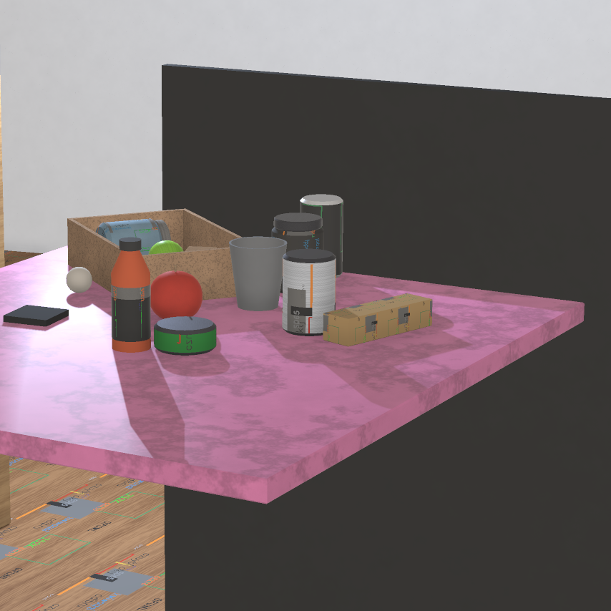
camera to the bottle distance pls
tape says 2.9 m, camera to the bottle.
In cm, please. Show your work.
Distance = 290.0 cm, as given
There's nothing to calculate: the depth is 290.0 cm.
